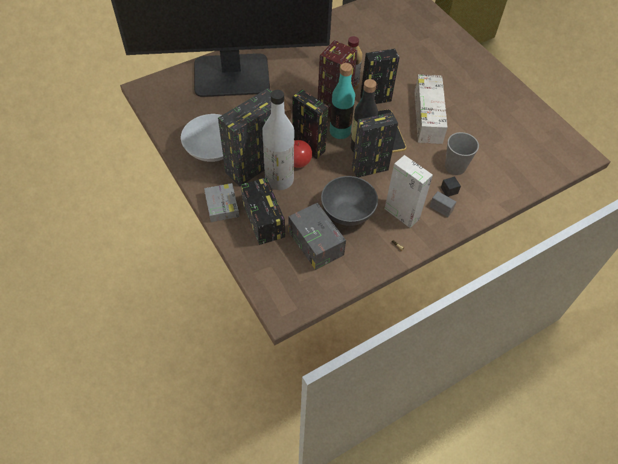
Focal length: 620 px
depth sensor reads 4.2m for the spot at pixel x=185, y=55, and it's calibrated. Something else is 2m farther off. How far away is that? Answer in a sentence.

That comes to 6.2m.

